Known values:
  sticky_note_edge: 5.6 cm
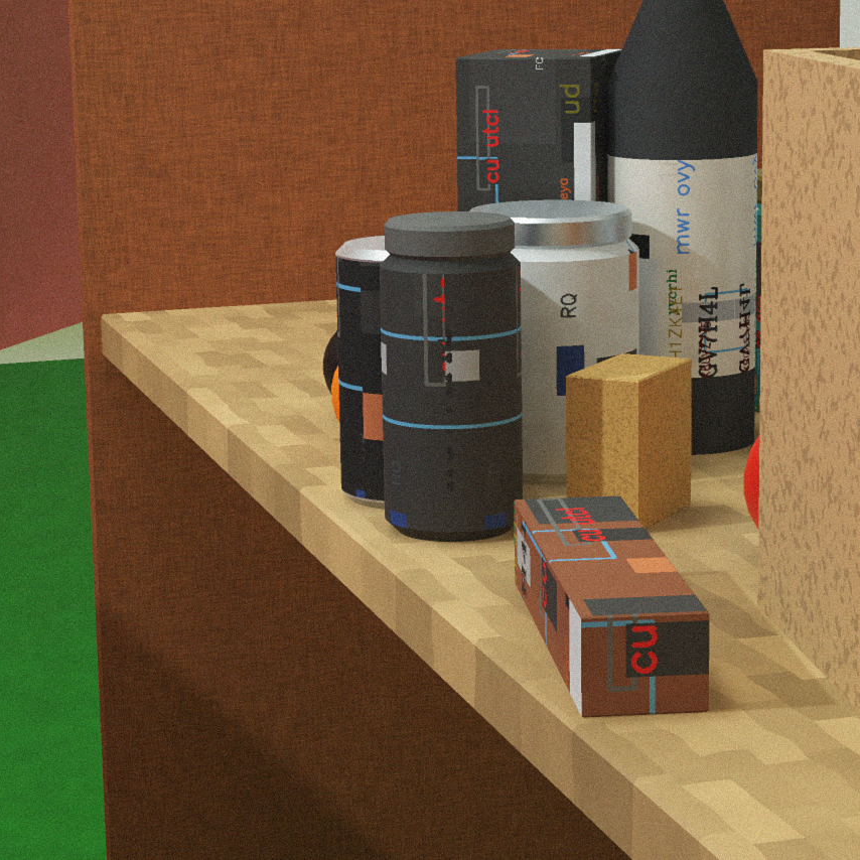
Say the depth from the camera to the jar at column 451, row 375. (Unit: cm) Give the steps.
Physical span ≈ 6.1 cm
Edges: (381, 378), (520, 375)
Span in the image = √((520 - 381)² + (378 - 375)²) = 139 px
Focal length ≈ 2530 px
Depth = focal length × physical span / span in the image = 2530 × 6.1 / 139 = 111.0 cm
